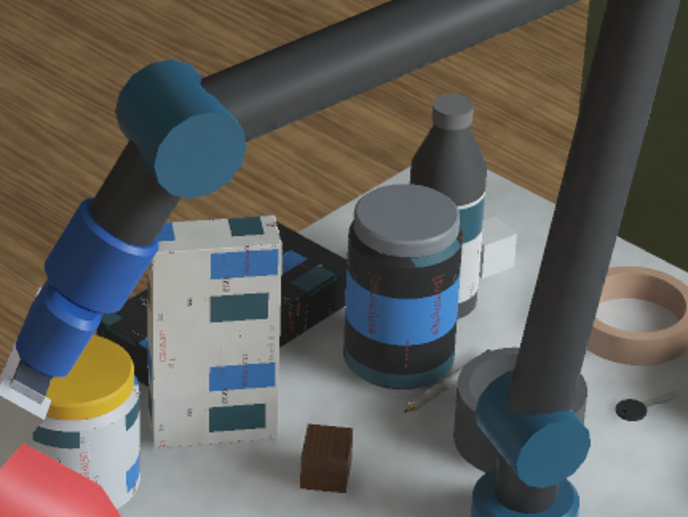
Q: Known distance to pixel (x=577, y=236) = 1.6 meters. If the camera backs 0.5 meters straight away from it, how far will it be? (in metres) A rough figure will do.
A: 2.1 meters
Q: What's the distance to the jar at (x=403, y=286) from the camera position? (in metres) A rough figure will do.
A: 1.8 meters
